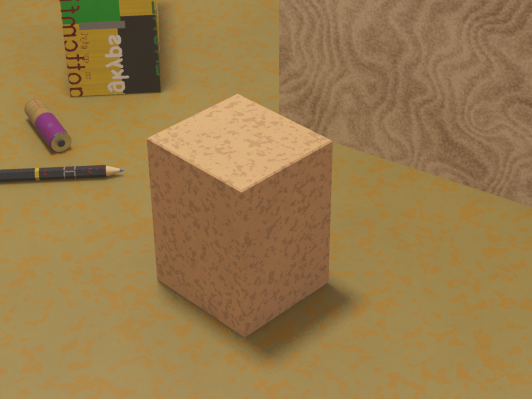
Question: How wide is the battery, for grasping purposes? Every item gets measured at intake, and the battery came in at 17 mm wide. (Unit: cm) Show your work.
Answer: Physical span ≈ 1.7 cm (from the question)
Answer: 1.7 cm
